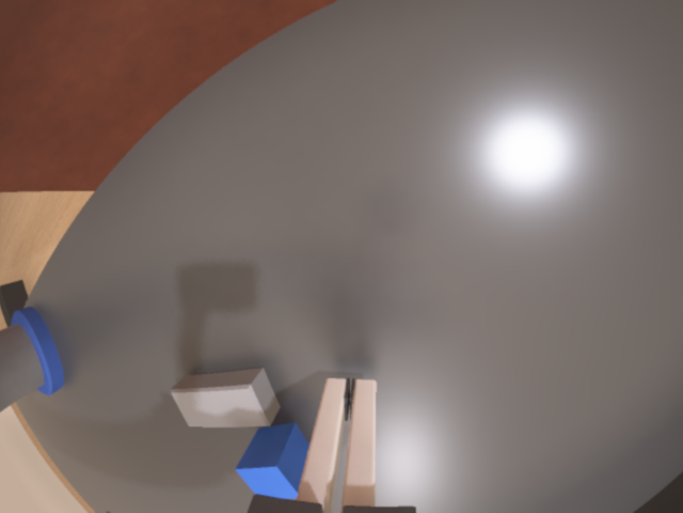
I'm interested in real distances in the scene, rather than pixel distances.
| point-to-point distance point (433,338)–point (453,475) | 10.3 cm |
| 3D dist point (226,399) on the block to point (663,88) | 32.2 cm |
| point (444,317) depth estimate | 13.5 cm |
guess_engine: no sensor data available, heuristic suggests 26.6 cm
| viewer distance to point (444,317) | 13.5 cm |
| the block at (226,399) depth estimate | 13.6 cm |
